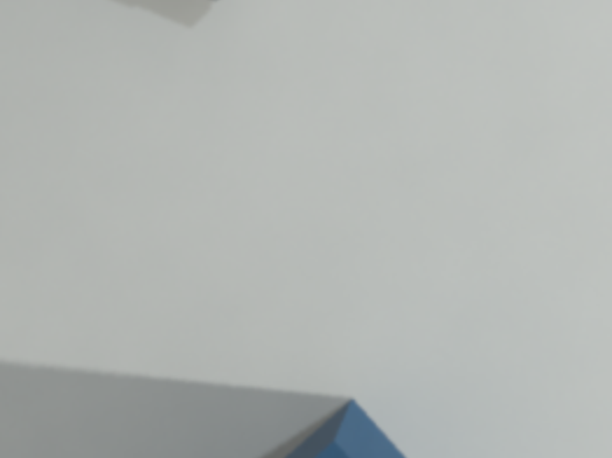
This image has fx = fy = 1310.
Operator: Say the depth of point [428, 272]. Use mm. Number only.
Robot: 219
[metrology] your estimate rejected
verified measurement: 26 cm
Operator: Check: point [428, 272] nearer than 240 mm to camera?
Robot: No
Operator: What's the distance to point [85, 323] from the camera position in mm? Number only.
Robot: 266
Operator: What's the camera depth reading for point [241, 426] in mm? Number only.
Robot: 263
